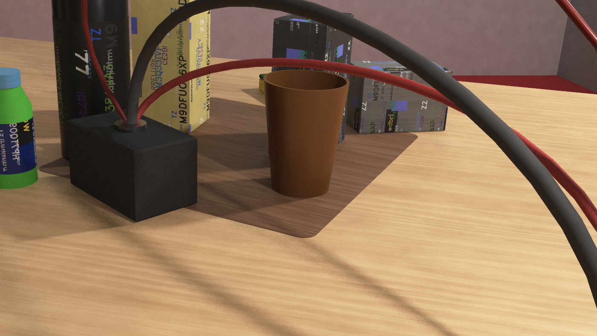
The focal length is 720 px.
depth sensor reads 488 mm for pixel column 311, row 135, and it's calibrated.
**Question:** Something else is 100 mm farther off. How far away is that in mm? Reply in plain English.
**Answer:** That comes to 588 mm.

